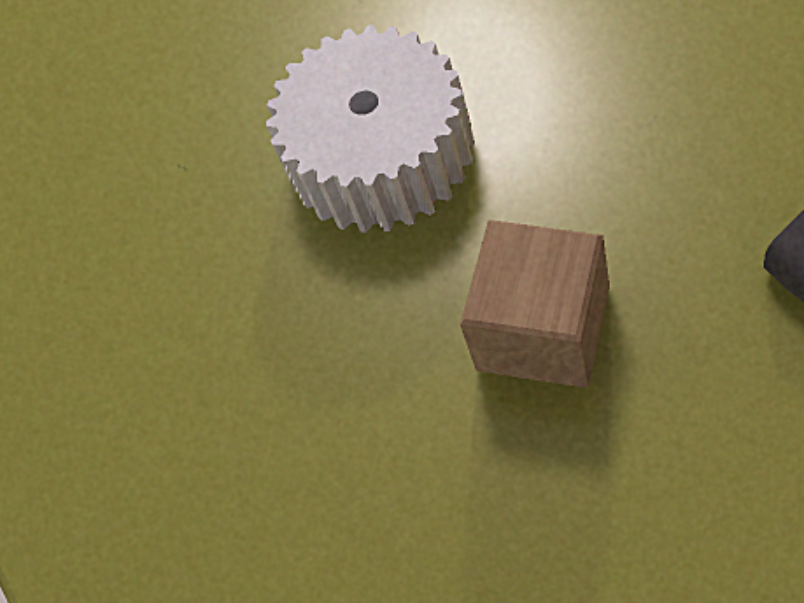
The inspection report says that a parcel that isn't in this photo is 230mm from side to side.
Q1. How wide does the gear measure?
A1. The gear measures 39mm across.

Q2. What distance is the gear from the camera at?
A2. The gear has a depth from the camera of 275mm.

